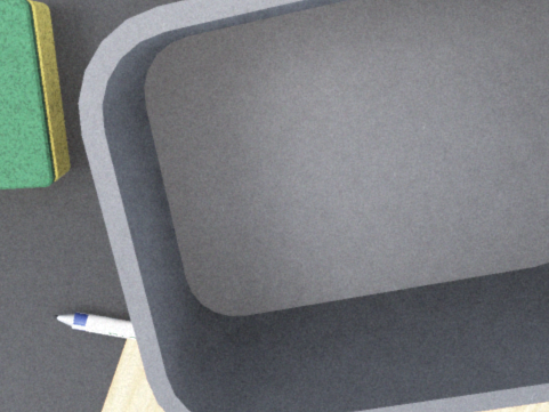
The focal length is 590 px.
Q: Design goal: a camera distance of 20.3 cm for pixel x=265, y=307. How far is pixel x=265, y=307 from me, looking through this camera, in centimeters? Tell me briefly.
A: Measured from the camera, pixel x=265, y=307 is 28.1 cm away.
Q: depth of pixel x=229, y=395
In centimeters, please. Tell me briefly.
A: Relative to the camera, pixel x=229, y=395 sits at a depth of 21.6 cm.
